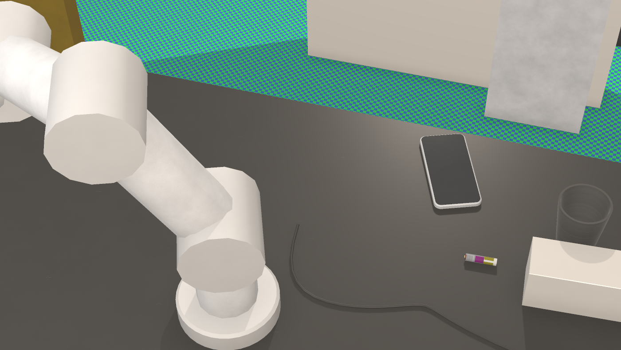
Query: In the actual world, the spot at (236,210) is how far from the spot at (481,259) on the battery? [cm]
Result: about 38.8cm
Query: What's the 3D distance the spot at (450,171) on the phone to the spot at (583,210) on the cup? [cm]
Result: about 21.1cm
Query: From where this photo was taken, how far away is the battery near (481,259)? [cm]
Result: about 143.5cm
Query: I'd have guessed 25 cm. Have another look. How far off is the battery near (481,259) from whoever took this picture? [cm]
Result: about 143.5cm
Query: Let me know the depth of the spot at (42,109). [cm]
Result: about 113.6cm
